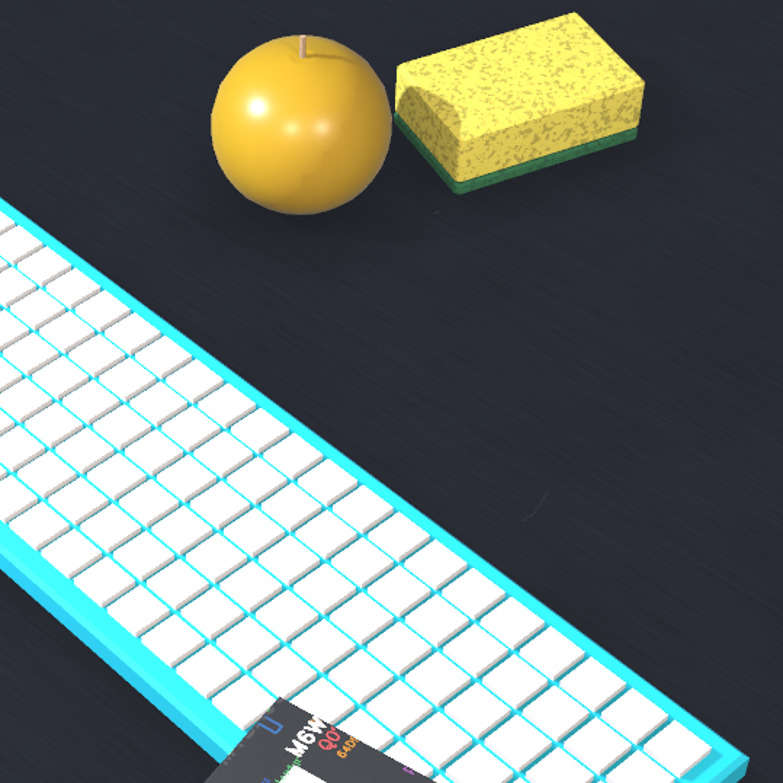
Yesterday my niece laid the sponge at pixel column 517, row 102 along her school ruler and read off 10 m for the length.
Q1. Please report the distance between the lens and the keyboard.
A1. 85.1 cm

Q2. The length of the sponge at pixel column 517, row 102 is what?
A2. 10 m can't be right. It looks like about 10.2 cm.

